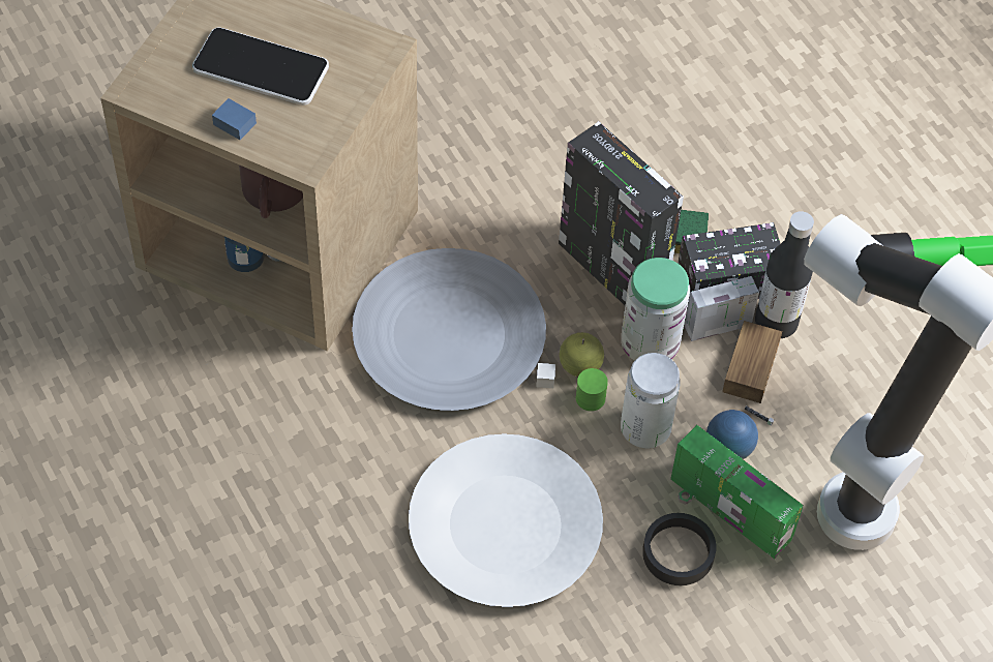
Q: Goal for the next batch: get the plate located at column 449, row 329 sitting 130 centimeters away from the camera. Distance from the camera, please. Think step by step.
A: Physical span ≈ 25.9 cm
Endpoints: (353, 329), (545, 329)
Apparent span = 545 - 353 = 192 px
Focal length ≈ 2080 px
Depth = focal length * physical span / apparent span = 2080 * 25.9 / 192 = 280.6 cm
